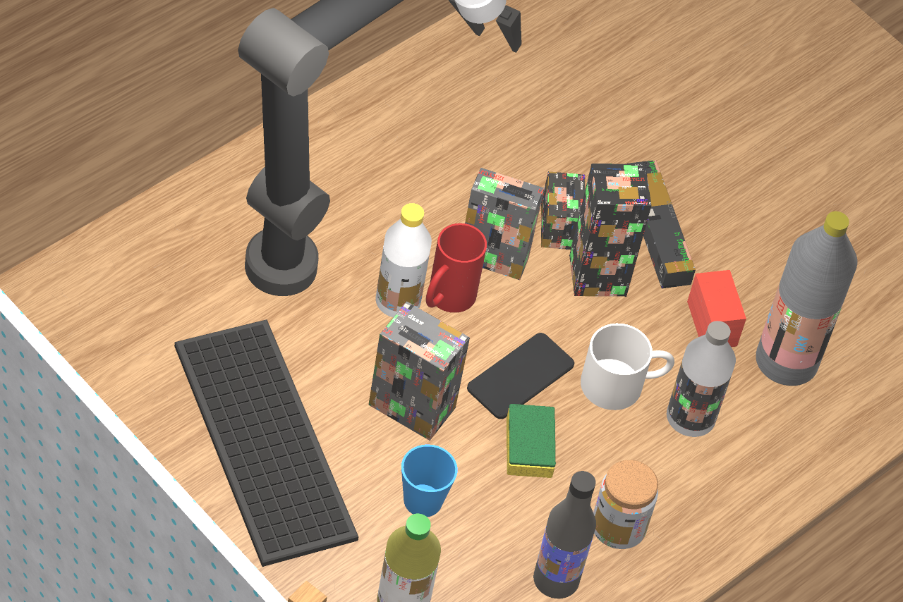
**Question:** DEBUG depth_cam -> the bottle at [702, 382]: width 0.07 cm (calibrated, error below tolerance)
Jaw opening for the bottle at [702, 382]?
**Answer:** 0.07 cm can't be right. It looks like about 0.07 meters.

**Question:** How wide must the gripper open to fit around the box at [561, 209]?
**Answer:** 0.06 meters.

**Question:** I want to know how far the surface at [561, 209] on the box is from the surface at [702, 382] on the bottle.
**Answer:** 0.36 meters.

